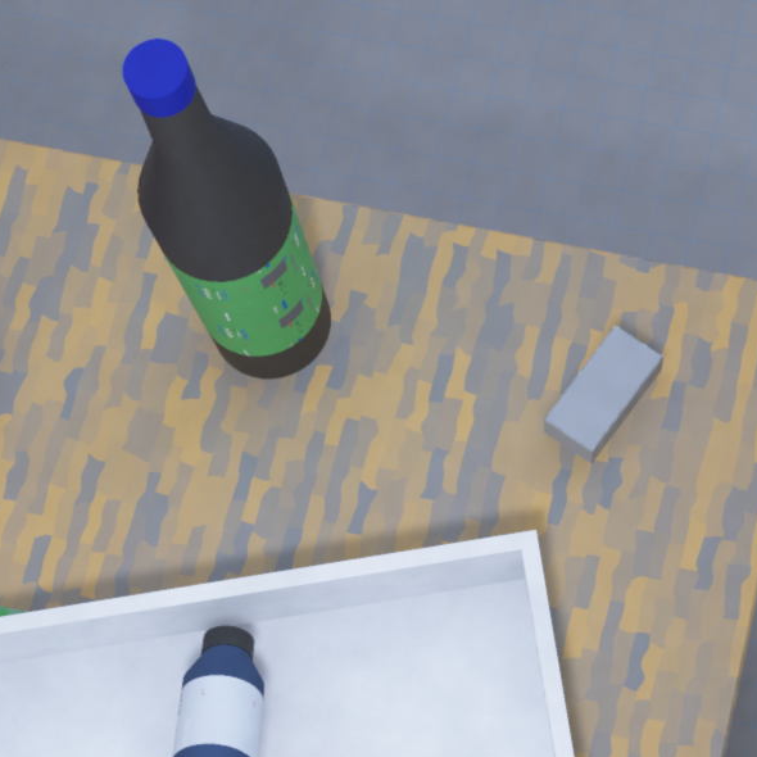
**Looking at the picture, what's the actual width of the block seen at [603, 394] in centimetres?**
3.9

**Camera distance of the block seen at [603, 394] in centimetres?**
96.8

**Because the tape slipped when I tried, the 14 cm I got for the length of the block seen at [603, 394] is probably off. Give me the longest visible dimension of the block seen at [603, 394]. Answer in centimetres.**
7.8

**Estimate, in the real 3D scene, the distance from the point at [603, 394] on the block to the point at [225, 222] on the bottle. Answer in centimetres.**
26.4

